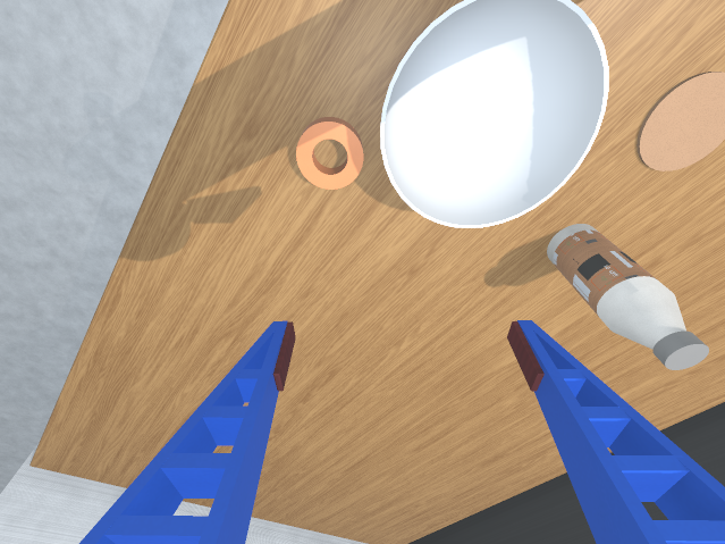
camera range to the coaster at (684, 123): 312 millimetres.
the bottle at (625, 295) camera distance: 288 millimetres.
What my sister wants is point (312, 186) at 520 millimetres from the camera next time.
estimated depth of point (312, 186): 341 millimetres.
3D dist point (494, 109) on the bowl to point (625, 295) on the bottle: 196 millimetres.
